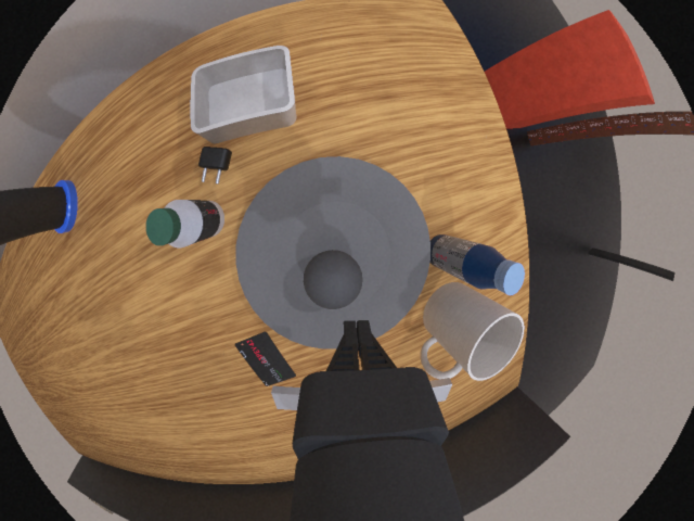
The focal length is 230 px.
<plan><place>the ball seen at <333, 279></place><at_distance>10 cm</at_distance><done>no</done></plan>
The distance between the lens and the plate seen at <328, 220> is 26.2 cm.
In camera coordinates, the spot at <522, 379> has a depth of 184.5 cm.
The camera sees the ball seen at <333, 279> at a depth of 21.4 cm.
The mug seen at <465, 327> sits 22.6 cm from the camera.
